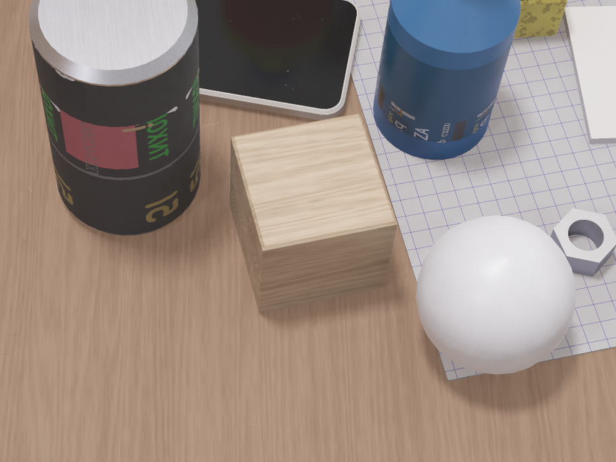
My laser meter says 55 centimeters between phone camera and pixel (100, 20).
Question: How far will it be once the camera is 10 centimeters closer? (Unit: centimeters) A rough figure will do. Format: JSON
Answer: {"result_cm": 45}

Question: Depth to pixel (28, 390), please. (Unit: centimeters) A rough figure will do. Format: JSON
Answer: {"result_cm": 60}

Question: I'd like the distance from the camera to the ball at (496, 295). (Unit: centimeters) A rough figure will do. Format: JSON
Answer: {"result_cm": 56}

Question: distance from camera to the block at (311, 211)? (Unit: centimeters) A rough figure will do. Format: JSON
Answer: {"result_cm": 59}

